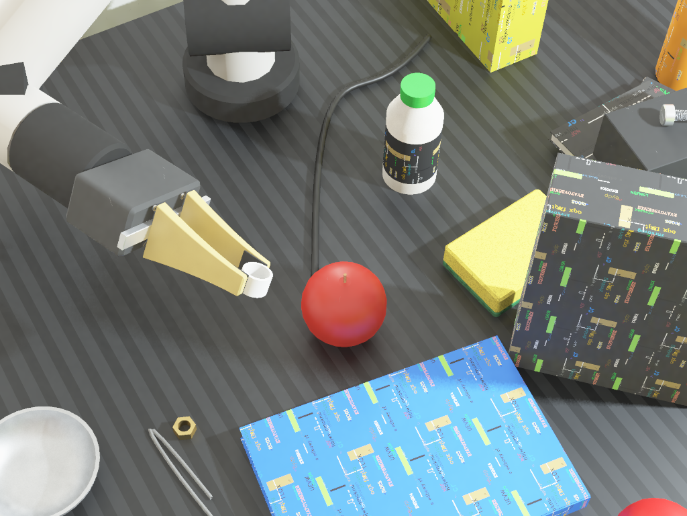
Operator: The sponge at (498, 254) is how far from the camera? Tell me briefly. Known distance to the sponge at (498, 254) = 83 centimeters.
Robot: The answer is 83 centimeters.
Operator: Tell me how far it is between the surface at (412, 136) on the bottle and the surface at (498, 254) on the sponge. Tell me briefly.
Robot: Straight line: 11 centimeters.
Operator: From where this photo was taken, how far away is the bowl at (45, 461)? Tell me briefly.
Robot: It's 75 centimeters away.
